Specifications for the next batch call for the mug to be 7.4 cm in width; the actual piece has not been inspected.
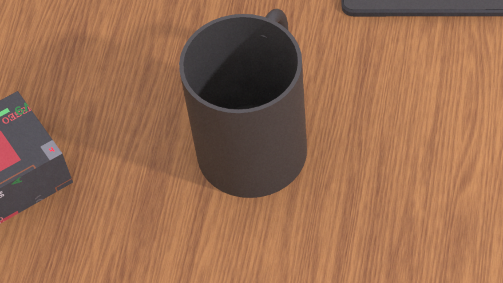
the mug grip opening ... 8.4 cm
